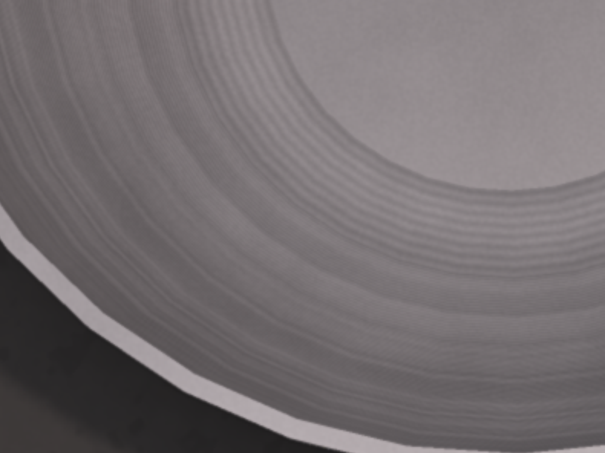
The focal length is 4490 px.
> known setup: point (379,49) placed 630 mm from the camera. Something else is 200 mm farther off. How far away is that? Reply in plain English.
Going by the figure you gave, it's 830 mm.
